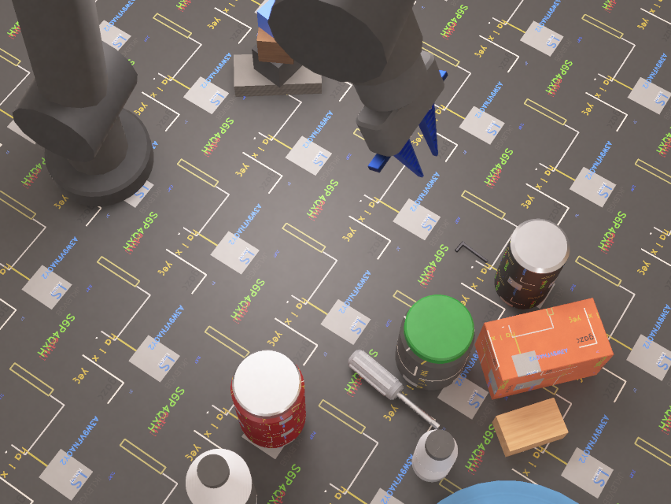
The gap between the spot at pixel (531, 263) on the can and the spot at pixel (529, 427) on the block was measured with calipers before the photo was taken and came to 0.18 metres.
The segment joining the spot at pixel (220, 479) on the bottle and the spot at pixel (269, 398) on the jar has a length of 0.106 metres.
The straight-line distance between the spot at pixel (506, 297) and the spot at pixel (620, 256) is 0.158 metres.
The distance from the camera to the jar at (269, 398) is 1.009 metres.
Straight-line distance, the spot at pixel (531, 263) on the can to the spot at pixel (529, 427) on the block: 0.18 metres.
